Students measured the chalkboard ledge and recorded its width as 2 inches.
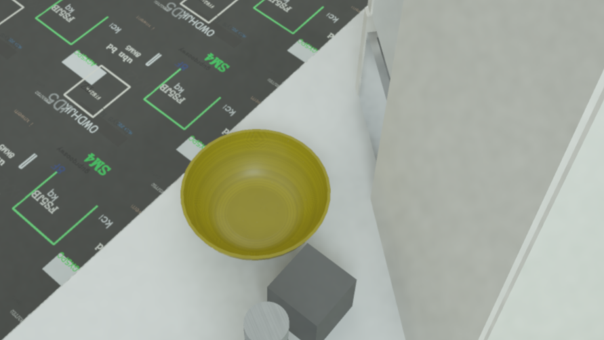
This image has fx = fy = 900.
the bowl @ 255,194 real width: 5.4 inches
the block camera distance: 31.2 inches
